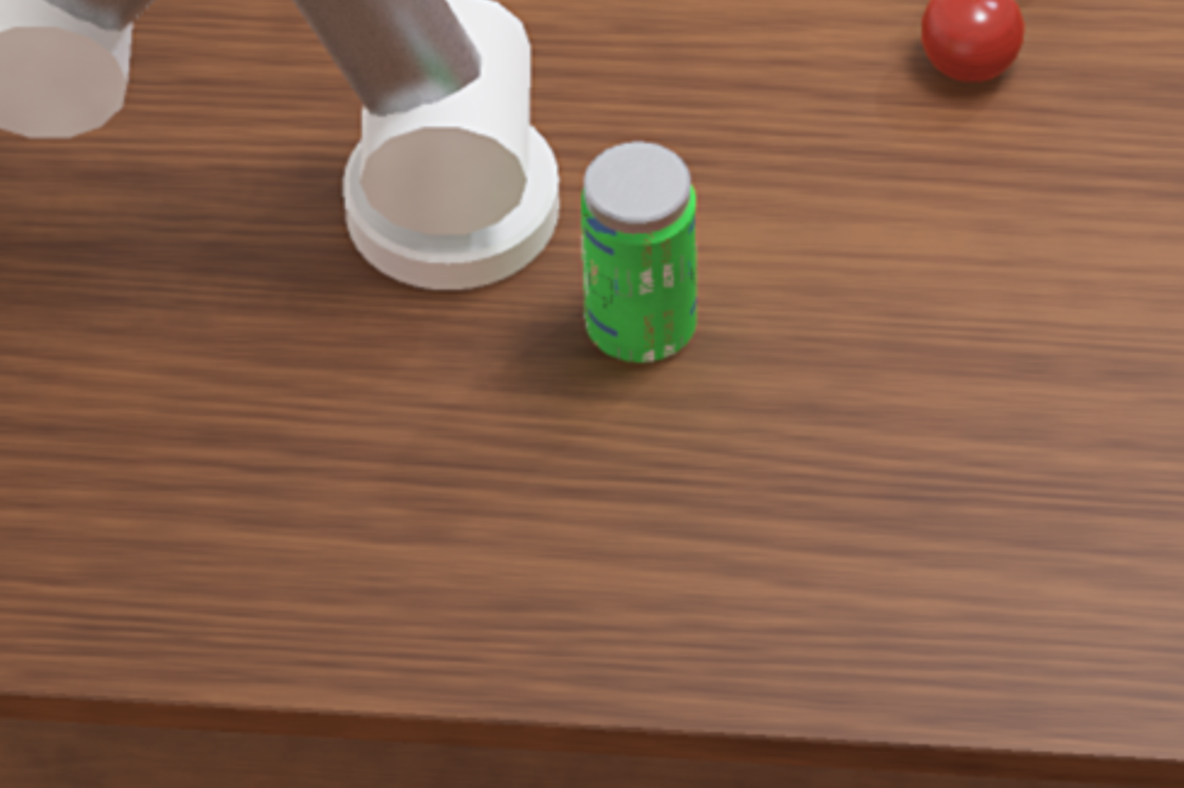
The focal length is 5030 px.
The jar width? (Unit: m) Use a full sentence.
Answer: The true width of the jar is 0.07 m.
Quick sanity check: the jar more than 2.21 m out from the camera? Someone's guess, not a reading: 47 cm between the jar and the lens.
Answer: Yes.
